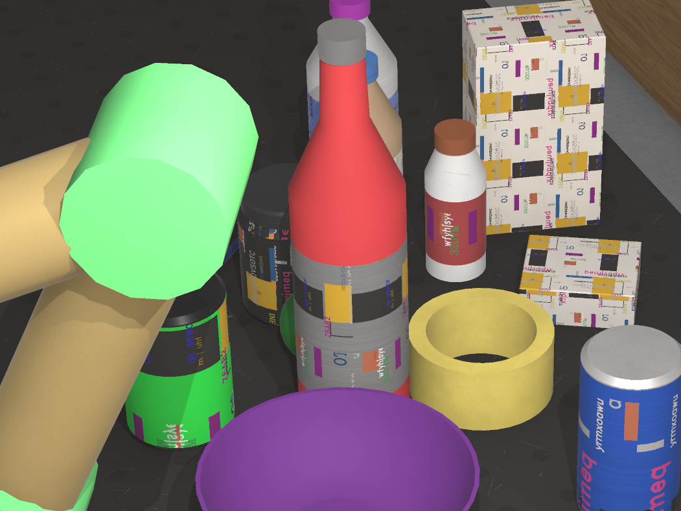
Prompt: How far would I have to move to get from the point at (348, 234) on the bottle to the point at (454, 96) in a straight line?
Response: approx. 503mm

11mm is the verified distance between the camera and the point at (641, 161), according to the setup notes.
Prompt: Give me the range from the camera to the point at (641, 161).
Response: About 3095mm, going by the photo. Is 11mm a typo?

